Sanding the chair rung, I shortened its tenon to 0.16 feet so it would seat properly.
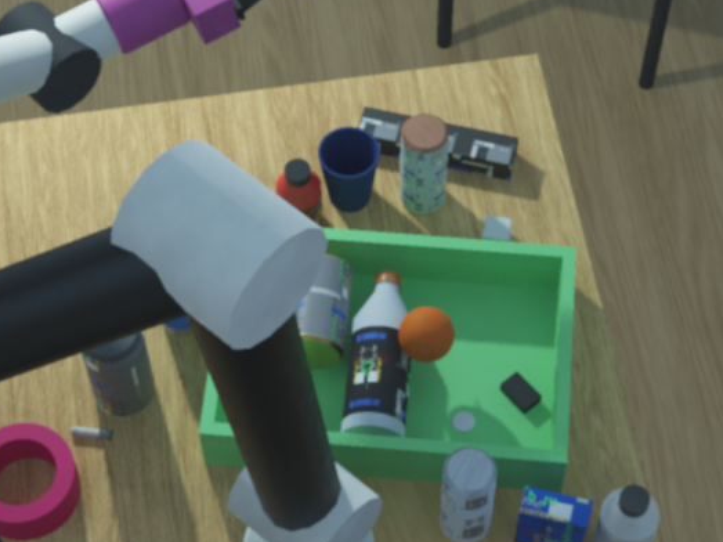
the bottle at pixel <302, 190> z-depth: 7 feet
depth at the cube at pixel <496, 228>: 7 feet
